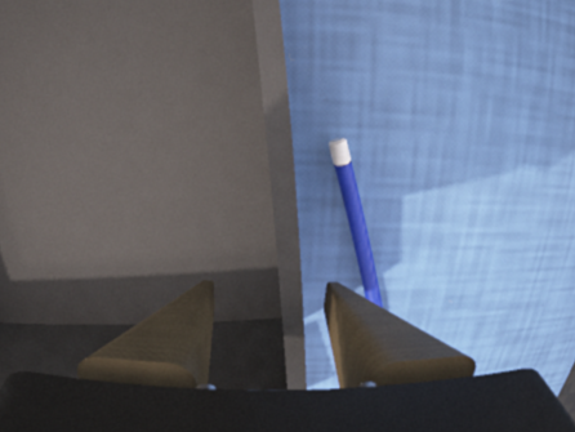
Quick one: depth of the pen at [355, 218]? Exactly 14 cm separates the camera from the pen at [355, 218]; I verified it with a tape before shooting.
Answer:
The answer is 14 cm.
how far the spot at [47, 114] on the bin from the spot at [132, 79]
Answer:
It comes to 3.4 cm.
